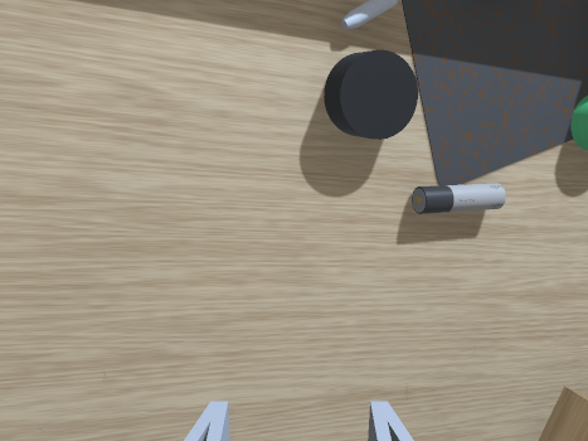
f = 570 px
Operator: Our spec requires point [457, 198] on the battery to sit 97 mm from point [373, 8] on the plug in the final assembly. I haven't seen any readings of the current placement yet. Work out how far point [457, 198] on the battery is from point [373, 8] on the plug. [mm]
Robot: 134
